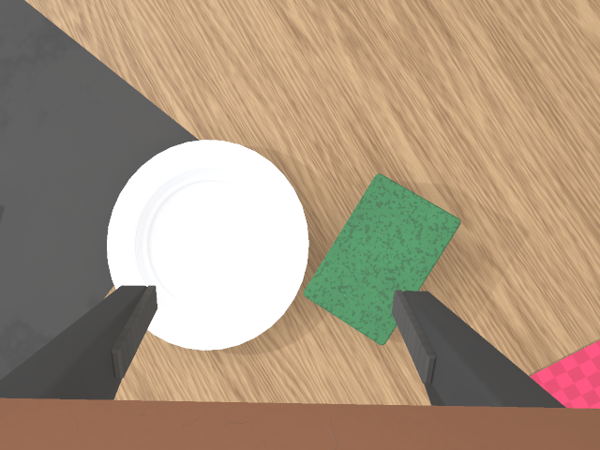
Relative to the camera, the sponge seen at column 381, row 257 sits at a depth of 33 centimeters.
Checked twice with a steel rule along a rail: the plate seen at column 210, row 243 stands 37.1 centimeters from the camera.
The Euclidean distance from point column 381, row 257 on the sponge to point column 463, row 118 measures 12.9 centimeters.
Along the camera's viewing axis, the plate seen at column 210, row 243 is 37.1 centimeters out.
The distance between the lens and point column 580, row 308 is 34 centimeters.
